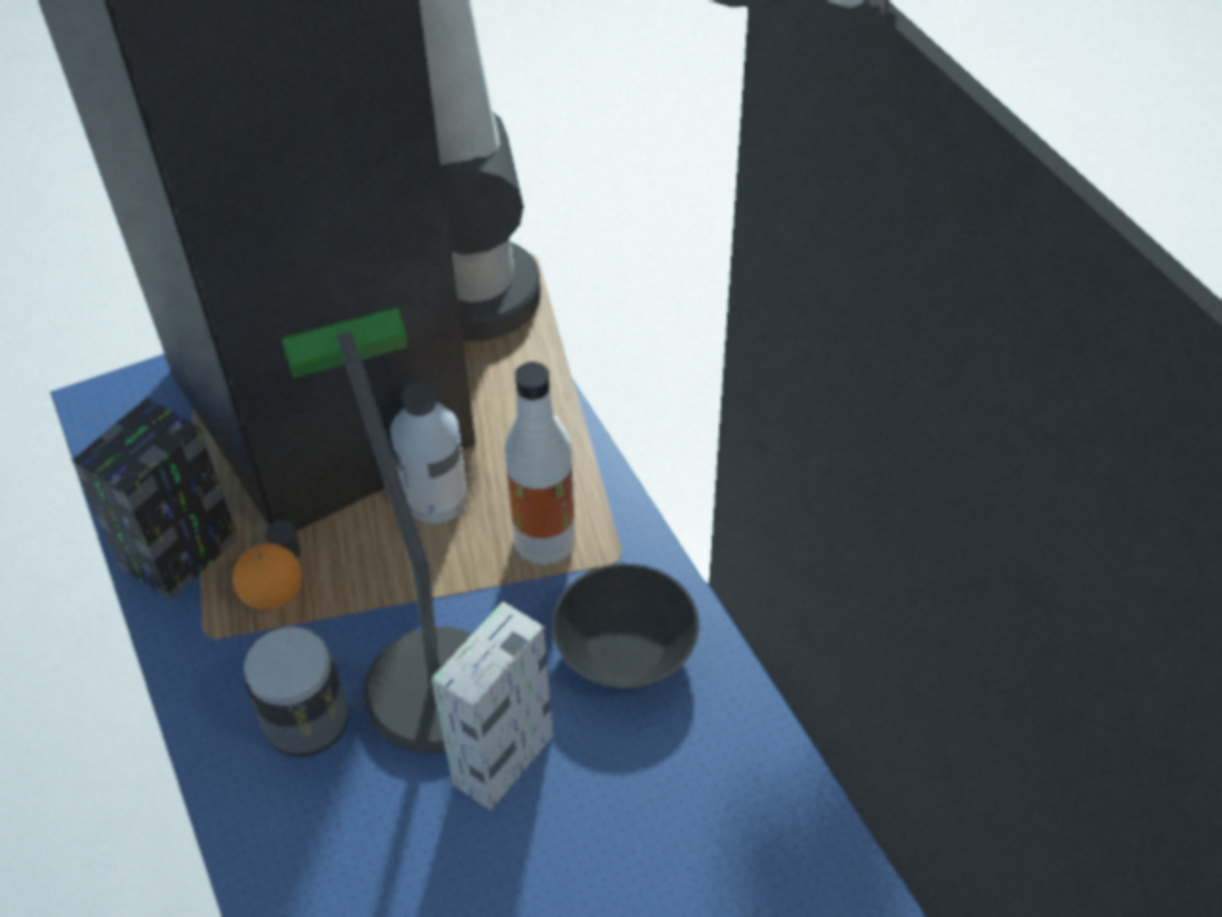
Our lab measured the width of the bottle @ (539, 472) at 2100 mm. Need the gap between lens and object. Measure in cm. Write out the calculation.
2100 mm can't be right, so I'll go by the picture.
Physical size ≈ 5.7 cm
Endpoints: (507, 465), (572, 459)
Size in pixels = sqrt((572 - 507)^2 + (465 - 459)^2) = 65 px
Focal length ≈ 1440 px
Depth = focal length * physical size / size in pixels = 1440 * 5.7 / 65 = 126.3 cm
